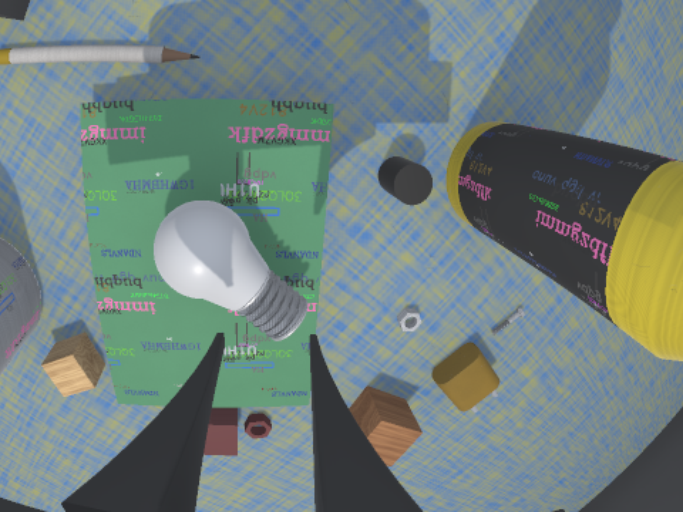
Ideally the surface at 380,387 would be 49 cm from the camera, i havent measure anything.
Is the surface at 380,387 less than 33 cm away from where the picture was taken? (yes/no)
Yes.

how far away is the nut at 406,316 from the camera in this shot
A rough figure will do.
25 cm.

